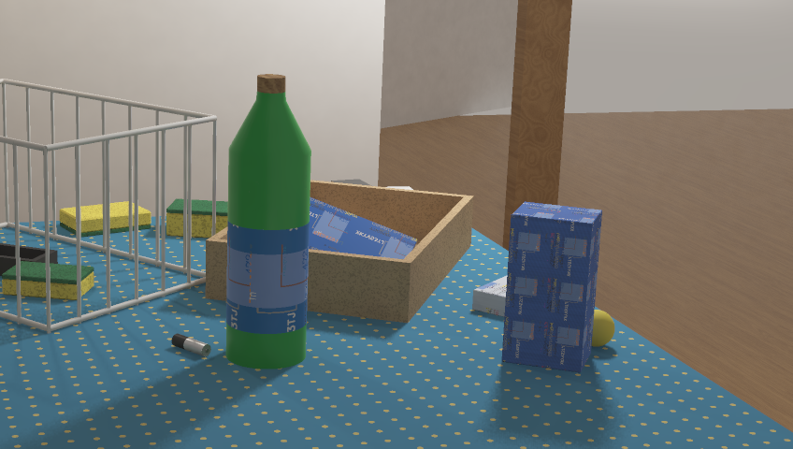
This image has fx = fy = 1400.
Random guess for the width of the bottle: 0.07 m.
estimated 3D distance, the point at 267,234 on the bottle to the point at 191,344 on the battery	0.17 m
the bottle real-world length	0.32 m
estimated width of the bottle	0.09 m
